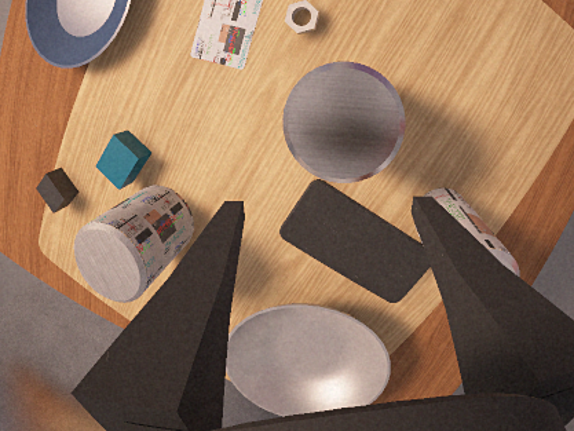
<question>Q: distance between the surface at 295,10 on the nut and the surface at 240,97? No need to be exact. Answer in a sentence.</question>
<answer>The Euclidean distance from the surface at 295,10 on the nut to the surface at 240,97 measures 4 inches.</answer>
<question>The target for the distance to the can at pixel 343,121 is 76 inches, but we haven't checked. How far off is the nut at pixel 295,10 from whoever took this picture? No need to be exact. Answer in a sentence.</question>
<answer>The range from the camera to the nut at pixel 295,10 is 11 inches.</answer>
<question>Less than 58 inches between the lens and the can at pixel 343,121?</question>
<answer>yes</answer>
